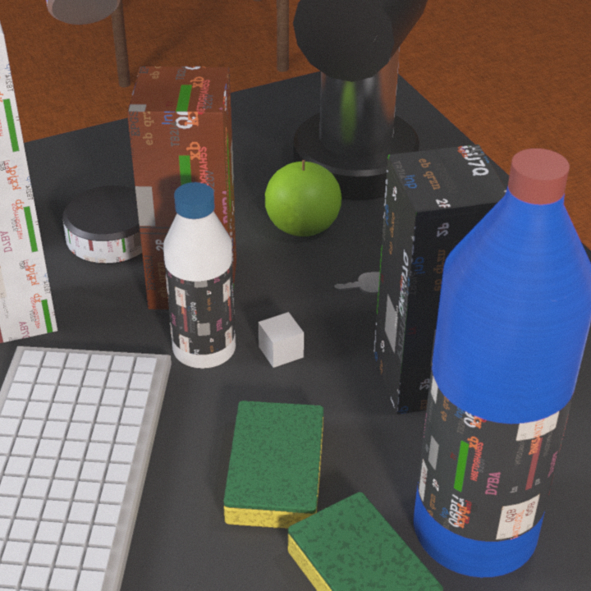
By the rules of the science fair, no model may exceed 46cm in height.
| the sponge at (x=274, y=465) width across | 6.5cm |
